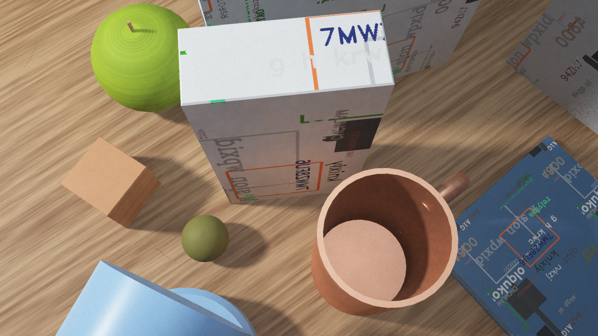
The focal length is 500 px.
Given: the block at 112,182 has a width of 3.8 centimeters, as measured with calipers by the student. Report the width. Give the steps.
Actual span ≈ 3.8 cm (your figure)
So the width is 3.8 cm.
